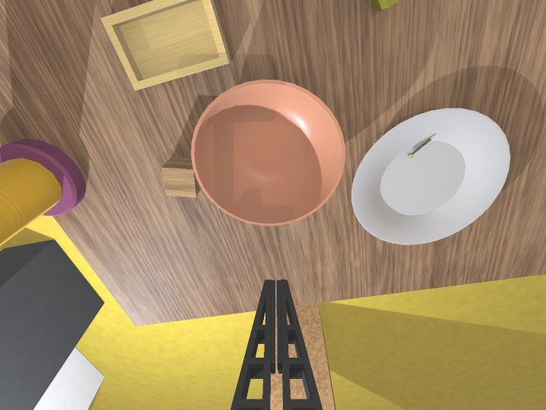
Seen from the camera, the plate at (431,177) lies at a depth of 306 mm.
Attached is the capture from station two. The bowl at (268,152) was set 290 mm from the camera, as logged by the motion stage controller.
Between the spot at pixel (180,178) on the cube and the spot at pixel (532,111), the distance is 363 mm.
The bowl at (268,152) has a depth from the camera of 290 mm.
